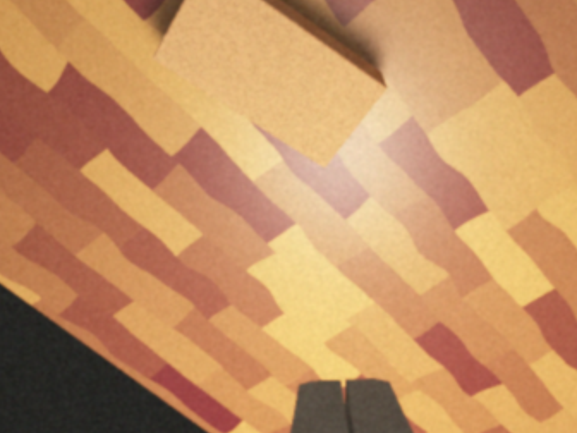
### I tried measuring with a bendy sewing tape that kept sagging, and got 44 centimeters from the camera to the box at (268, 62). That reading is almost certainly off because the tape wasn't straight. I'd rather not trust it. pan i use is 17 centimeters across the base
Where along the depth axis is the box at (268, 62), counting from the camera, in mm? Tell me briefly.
That's 372 millimetres.

